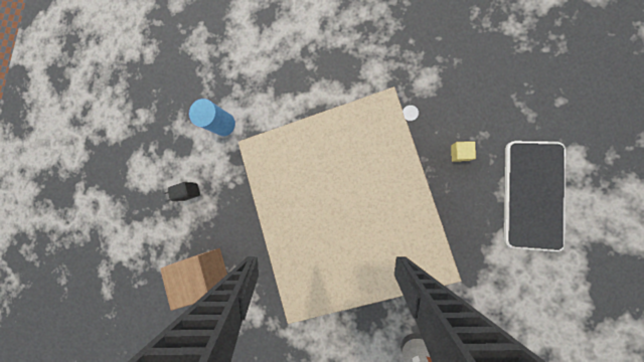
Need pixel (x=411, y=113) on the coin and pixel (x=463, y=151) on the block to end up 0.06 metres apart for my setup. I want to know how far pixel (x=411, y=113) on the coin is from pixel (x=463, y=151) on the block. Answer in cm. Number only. 9.1
